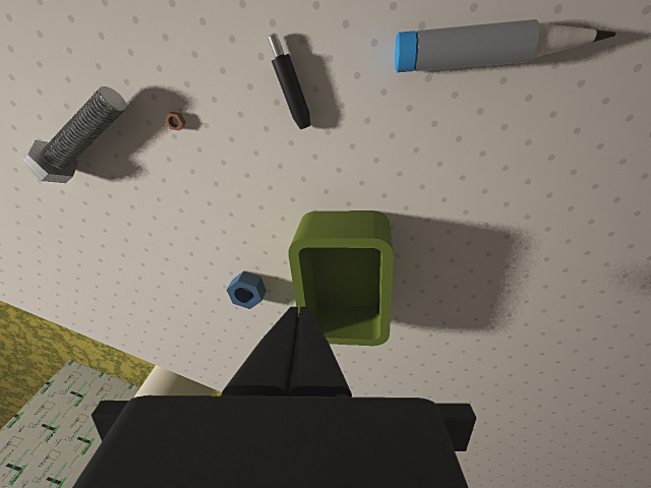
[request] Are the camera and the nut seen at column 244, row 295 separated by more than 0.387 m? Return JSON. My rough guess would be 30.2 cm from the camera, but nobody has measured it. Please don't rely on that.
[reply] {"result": false}
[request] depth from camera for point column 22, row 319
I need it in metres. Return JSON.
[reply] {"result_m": 1.693}
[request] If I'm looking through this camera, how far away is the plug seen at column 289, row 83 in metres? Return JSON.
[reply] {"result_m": 0.17}
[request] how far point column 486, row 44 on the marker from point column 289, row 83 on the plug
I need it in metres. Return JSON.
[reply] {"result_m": 0.097}
